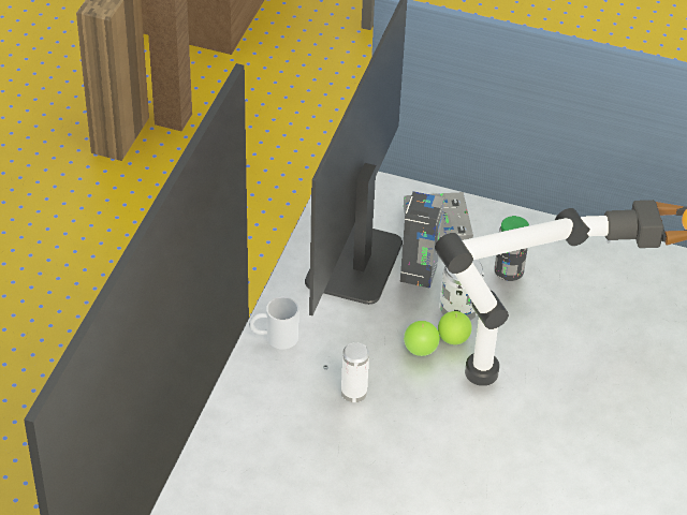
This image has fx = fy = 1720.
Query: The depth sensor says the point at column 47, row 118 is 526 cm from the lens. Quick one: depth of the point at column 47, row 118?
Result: 526 cm.
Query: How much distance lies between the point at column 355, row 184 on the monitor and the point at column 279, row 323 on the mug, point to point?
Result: 33 cm.
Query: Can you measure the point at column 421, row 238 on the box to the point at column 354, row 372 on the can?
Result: 37 cm.
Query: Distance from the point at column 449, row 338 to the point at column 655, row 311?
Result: 47 cm.
